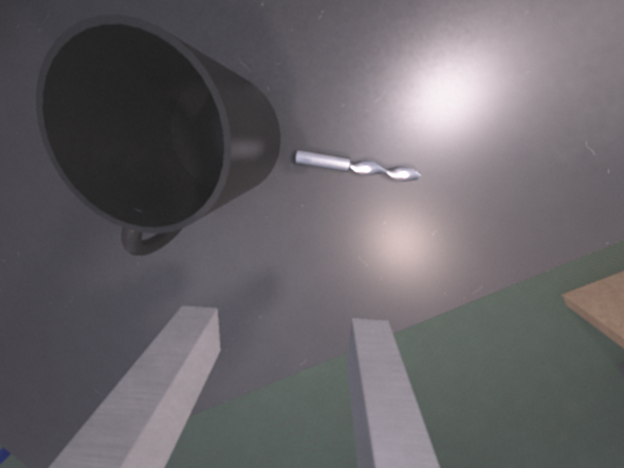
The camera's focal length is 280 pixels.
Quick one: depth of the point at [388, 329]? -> 9.9 cm.
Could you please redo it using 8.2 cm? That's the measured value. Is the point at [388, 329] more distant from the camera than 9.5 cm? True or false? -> False.
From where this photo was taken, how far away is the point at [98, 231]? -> 21.1 cm.
